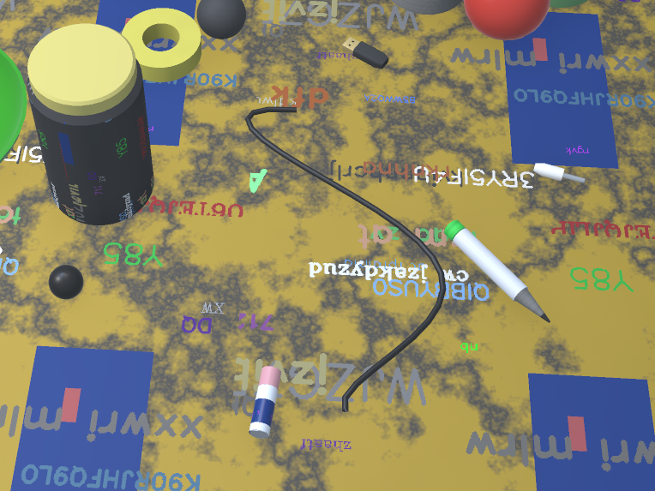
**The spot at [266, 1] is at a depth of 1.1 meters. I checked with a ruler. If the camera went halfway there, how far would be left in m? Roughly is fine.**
That comes to 0.55 meters.

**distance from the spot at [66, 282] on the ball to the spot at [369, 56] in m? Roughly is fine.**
Straight-line distance, the spot at [66, 282] on the ball to the spot at [369, 56]: 0.34 meters.

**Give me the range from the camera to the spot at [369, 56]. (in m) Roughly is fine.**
The z-distance from the camera to the spot at [369, 56] is 1.06 meters.

